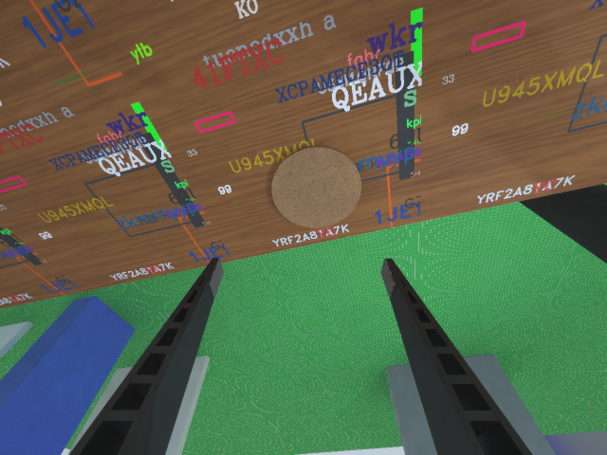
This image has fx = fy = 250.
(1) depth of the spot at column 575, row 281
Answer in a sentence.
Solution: The depth at the spot at column 575, row 281 is 141 centimeters.
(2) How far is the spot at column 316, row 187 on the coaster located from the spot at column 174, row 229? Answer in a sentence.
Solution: The straight-line distance between the spot at column 316, row 187 on the coaster and the spot at column 174, row 229 is 18 centimeters.
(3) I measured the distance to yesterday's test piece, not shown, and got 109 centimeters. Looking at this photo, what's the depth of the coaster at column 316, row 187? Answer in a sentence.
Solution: Seen from the camera, the coaster at column 316, row 187 lies at a depth of 25 centimeters.
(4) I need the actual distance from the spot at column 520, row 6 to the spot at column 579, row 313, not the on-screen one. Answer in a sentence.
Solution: A string stretched from the spot at column 520, row 6 to the spot at column 579, row 313 would measure 227 centimeters.
